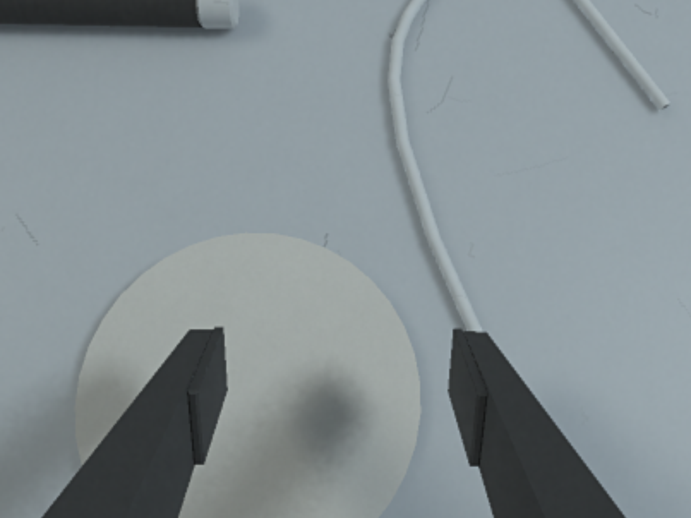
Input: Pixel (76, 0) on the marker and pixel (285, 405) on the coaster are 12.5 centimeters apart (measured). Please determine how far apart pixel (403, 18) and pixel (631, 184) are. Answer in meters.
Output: Roughly 0.081 meters
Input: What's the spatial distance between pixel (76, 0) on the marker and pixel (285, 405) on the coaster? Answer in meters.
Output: 0.125 meters
